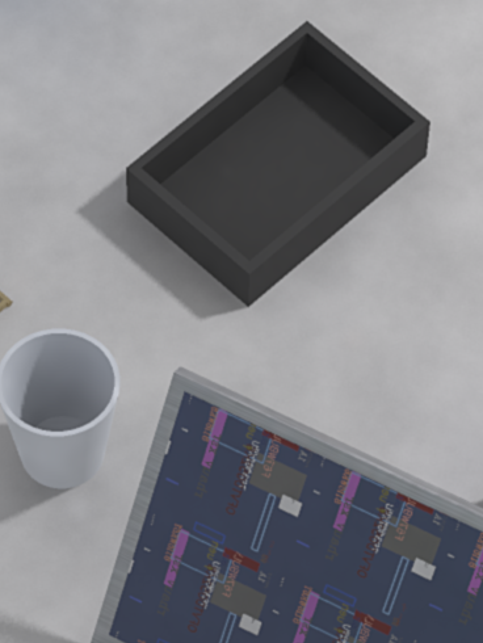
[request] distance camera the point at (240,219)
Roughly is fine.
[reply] Approx. 7 feet.
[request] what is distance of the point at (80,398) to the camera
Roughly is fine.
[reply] Approx. 7 feet.
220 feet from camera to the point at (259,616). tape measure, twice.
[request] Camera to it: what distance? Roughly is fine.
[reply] That 220 feet doesn't fit this picture. I'd estimate 6 feet.
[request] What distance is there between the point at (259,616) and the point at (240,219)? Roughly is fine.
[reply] Approx. 1 foot.
